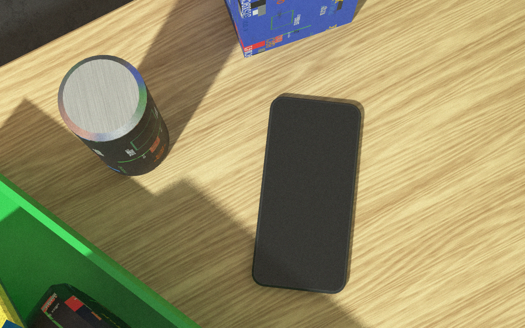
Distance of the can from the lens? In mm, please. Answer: 496 mm
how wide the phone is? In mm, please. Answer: 67 mm
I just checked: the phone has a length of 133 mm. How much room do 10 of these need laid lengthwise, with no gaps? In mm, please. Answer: 1330 mm
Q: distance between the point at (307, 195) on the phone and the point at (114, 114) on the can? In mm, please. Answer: 167 mm
